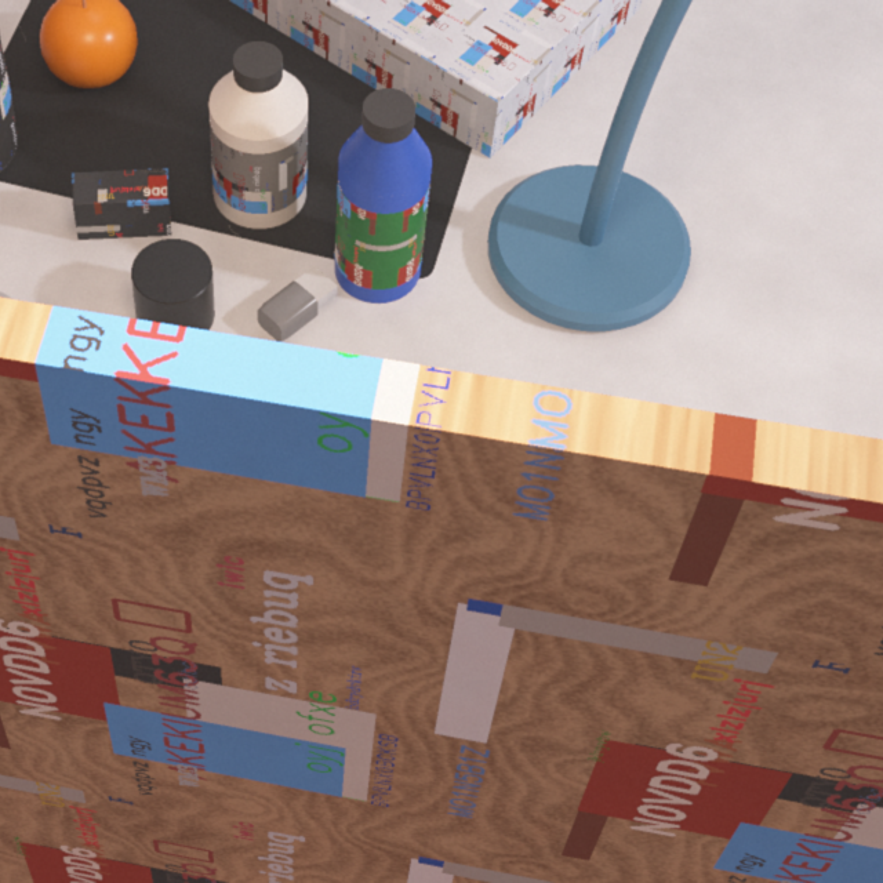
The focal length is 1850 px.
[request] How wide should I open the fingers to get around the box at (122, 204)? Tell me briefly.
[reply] Edge to edge, the box at (122, 204) spans 43 mm.
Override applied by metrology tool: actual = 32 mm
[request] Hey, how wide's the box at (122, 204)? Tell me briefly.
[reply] The box at (122, 204) measures 32 mm across.
